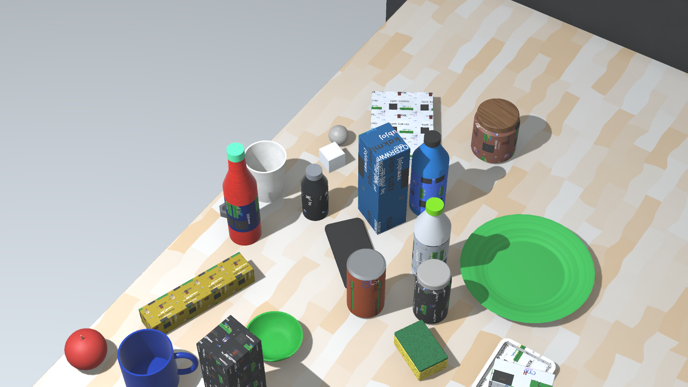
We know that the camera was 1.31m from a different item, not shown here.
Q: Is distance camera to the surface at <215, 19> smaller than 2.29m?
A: no
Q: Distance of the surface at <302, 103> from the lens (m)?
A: roughly 3.38m
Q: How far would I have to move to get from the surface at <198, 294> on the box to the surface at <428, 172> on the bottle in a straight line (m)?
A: roughly 0.46m
